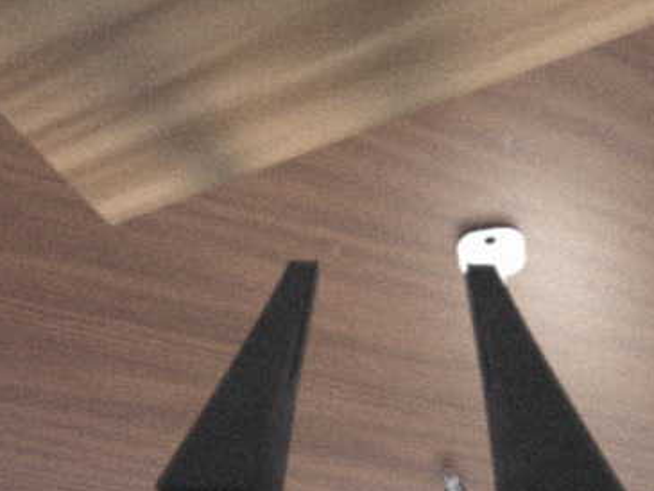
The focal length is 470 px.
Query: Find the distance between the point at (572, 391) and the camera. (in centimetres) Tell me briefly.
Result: Around 18 centimetres.
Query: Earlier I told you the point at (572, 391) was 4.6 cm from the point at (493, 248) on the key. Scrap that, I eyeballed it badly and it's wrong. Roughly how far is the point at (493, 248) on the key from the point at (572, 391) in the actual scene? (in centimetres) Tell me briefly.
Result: Roughly 8.9 centimetres in a straight line.
